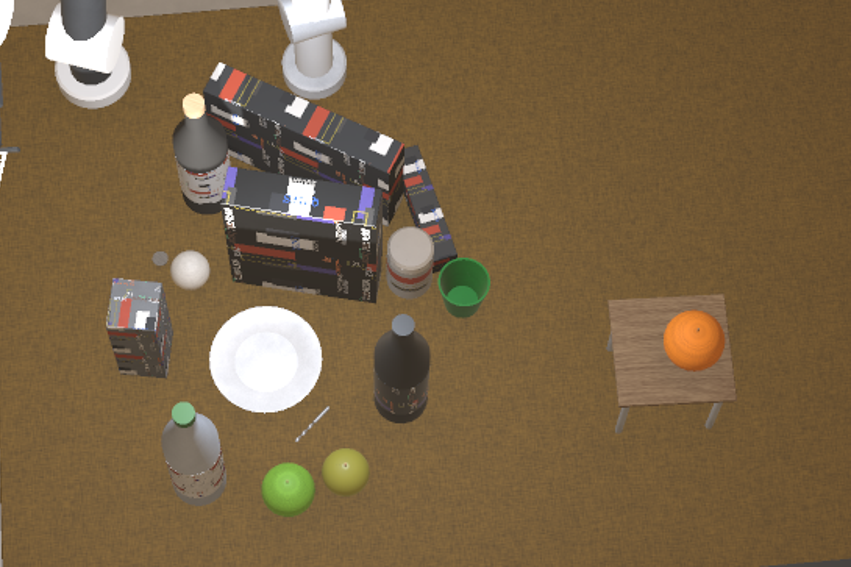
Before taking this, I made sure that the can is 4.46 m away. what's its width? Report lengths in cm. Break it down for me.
Depth: about 446.0 cm, as given
Opposite edges: (388, 262), (431, 262)
Size in the image = 431 - 388 = 43 px
Focal length: about 2340 px
Actual size = depth * size in the image / focal length = 446.0 * 43 / 2340 = 8.2 cm
